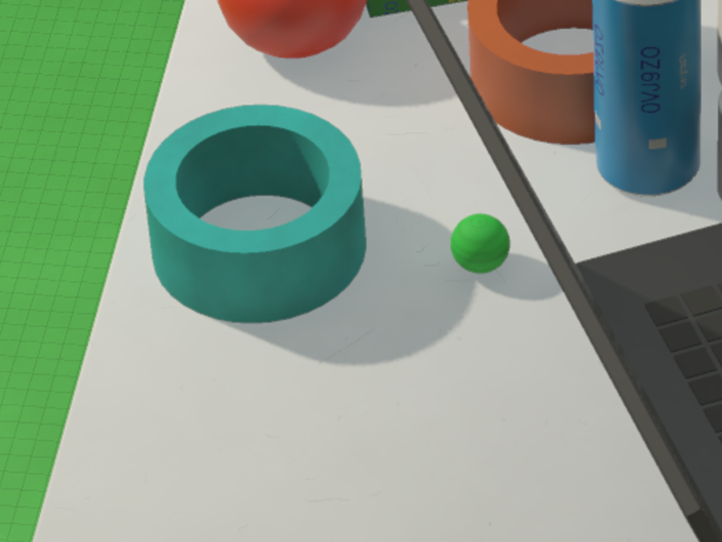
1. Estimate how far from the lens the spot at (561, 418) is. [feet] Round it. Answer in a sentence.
The spot at (561, 418) is at a depth of 6 feet.
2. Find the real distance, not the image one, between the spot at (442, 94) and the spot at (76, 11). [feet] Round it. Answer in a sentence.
The spot at (442, 94) and the spot at (76, 11) are 3 feet apart.
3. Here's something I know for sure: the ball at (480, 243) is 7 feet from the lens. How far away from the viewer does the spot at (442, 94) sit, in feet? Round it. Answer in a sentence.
The distance from the camera to the spot at (442, 94) is 7 feet.
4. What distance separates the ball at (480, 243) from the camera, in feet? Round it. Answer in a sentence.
In camera coordinates, the ball at (480, 243) has a depth of 7 feet.
